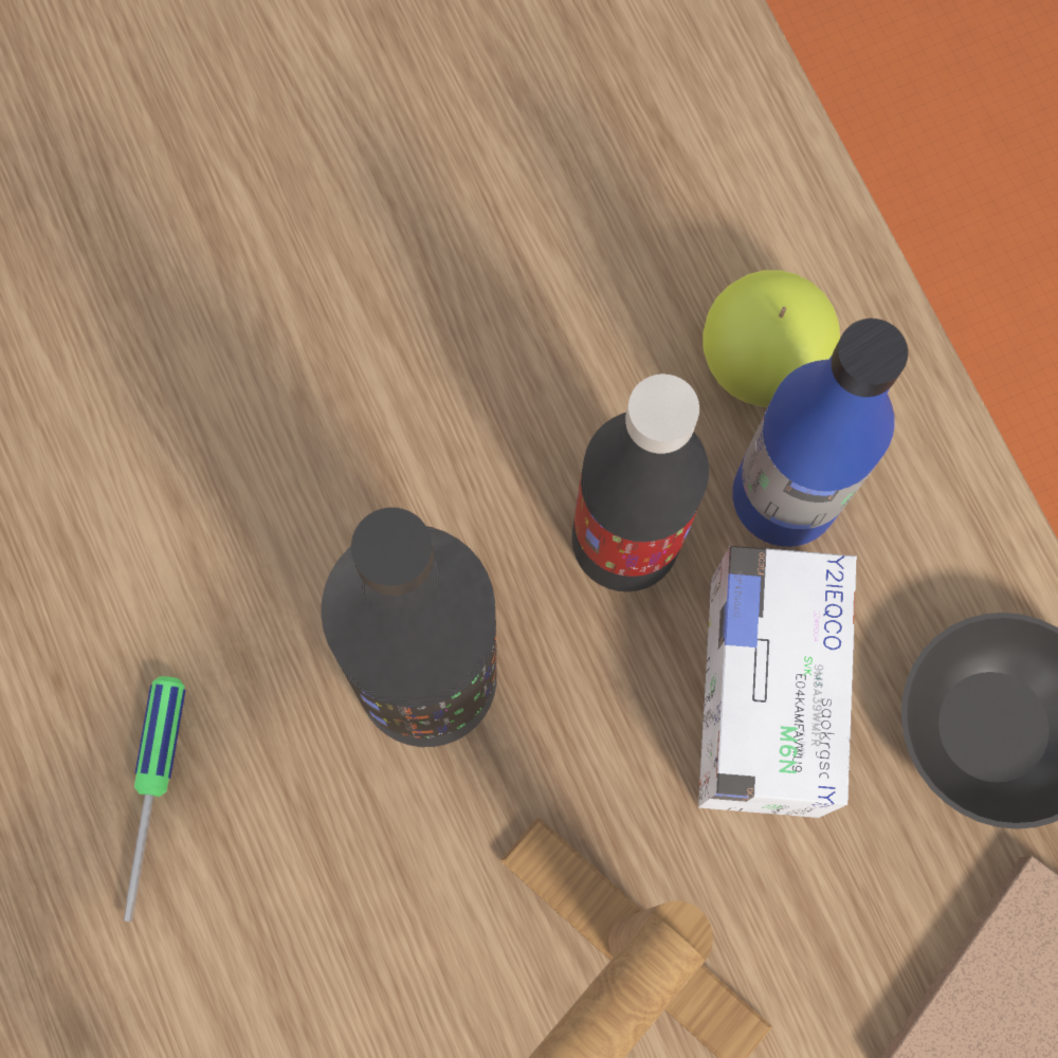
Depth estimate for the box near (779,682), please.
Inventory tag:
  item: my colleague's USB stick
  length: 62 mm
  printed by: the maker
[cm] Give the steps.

True size ~ 13.4 cm
Endpoints: (772, 812), (787, 550)
Size in pixels = sqrt((787 - 772)**2 + (812 - 550)**2) = 262 px
Focal length ~ 1700 px
Distance = focal length * true size / size in pixels = 1700 * 13.4 / 262 = 86.9 cm
